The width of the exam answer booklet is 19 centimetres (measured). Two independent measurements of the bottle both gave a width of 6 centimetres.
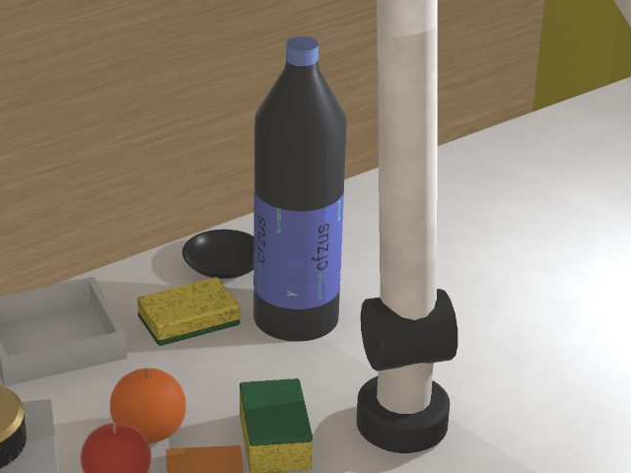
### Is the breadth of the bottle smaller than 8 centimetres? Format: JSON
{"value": true}

